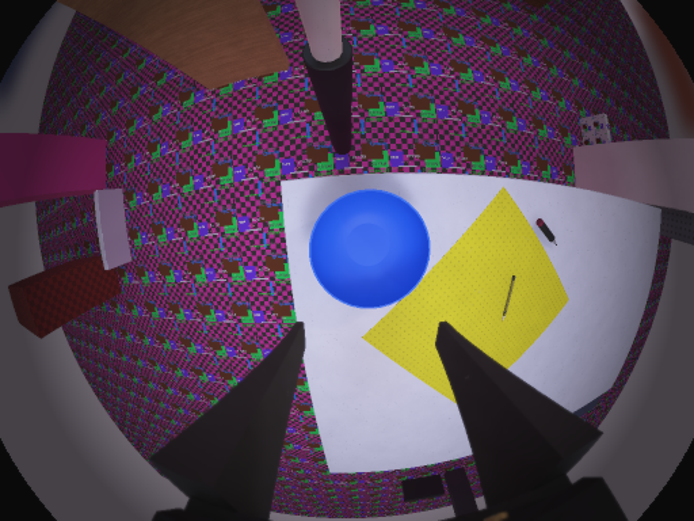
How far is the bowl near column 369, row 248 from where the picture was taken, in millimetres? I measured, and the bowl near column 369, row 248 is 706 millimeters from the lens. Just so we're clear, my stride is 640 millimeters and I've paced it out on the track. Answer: 706
